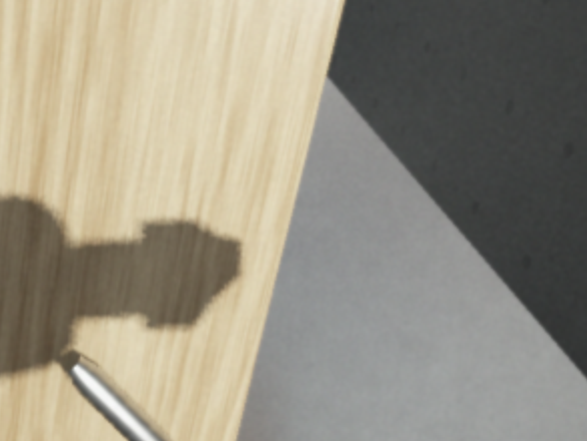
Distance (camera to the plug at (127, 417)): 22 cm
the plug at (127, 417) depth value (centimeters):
22
